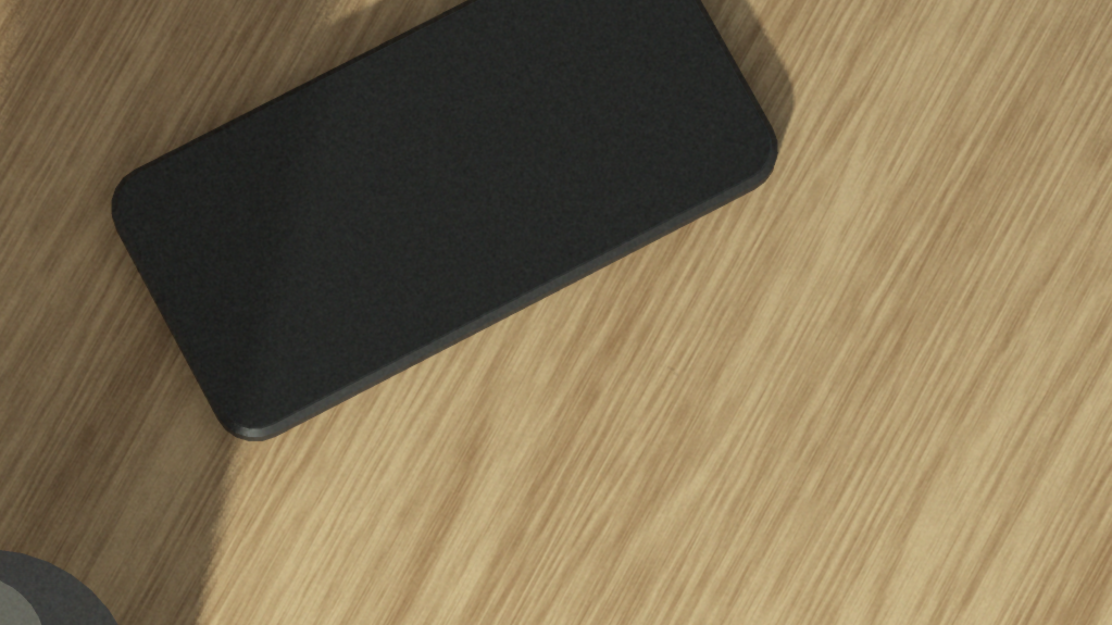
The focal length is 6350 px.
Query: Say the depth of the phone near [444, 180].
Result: The phone near [444, 180] sits about 1.44 meters away.
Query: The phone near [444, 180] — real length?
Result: It measures roughly 0.14 meters.
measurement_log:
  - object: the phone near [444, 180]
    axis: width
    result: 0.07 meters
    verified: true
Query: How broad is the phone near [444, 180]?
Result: That's given as 0.07 meters.
